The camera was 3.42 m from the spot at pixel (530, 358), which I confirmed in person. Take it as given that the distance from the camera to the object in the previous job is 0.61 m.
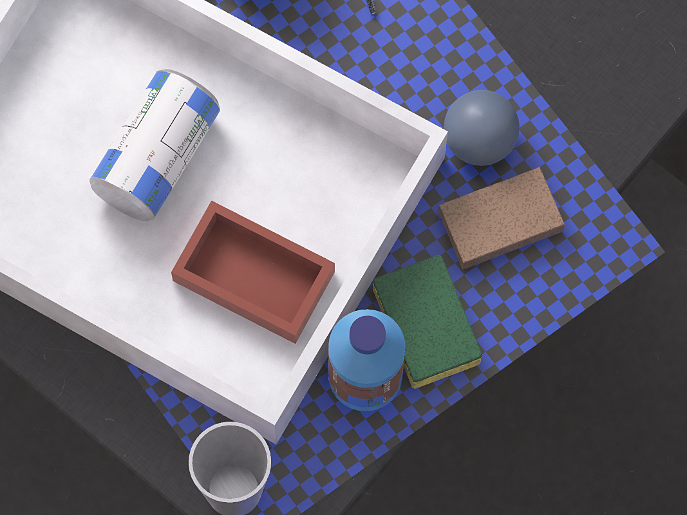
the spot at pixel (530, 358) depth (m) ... 3.42
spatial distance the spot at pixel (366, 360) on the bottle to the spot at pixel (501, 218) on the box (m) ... 0.22
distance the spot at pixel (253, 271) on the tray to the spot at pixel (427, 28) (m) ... 0.28
